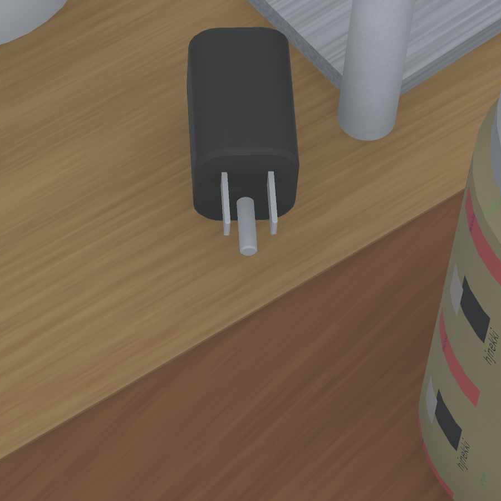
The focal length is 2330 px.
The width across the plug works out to 2.9 centimeters.
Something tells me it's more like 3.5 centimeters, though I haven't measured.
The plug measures 2.9 centimeters across.
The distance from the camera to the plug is 63.1 centimeters.
